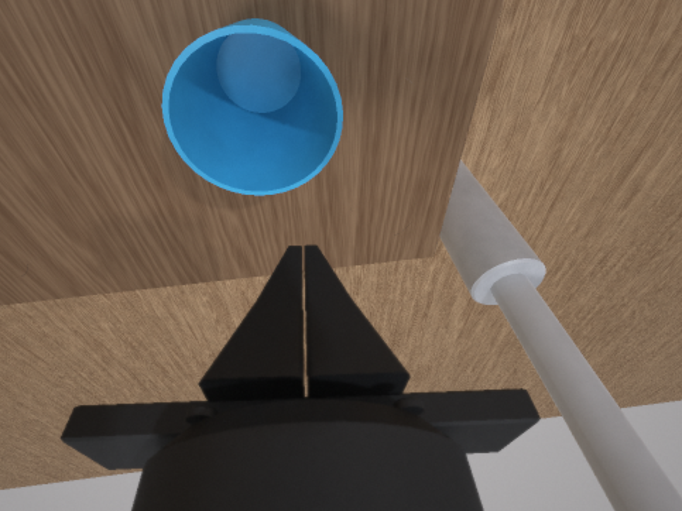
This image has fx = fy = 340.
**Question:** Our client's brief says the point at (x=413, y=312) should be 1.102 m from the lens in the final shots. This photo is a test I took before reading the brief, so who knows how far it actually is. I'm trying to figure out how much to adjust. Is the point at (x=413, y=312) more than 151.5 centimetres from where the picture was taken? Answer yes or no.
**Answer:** Yes

